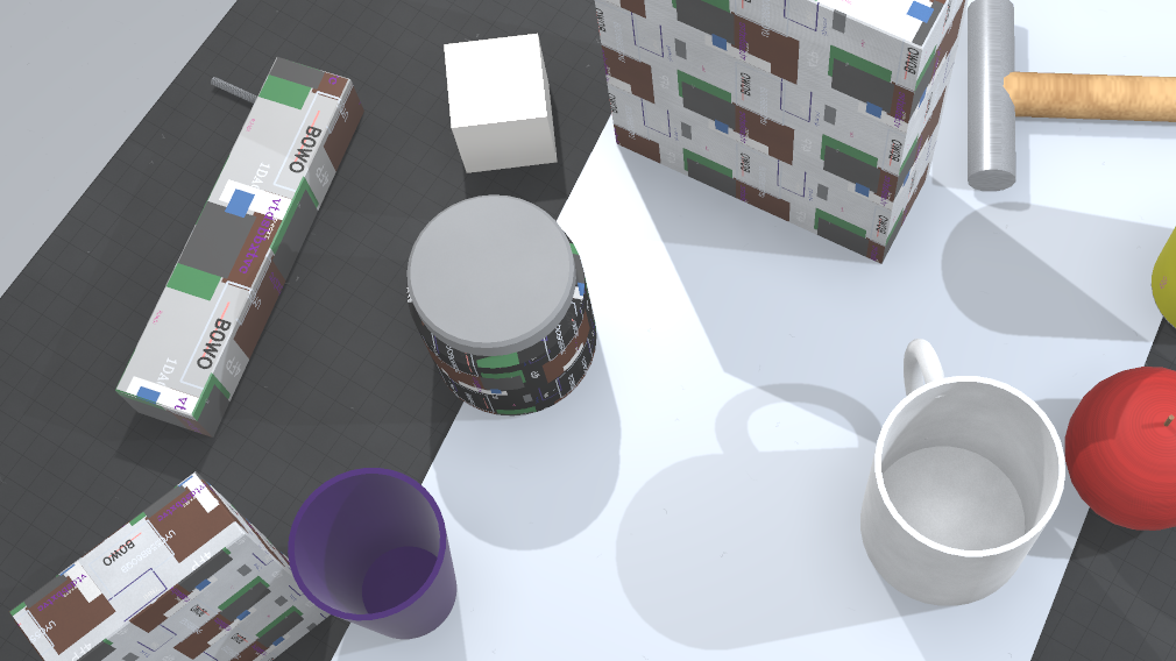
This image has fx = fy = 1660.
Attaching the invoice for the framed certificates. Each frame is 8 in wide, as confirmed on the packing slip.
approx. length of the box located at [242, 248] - 8 in.
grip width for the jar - 3 in.
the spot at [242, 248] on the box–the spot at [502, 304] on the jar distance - 7 in.
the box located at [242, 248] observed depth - 35 in.
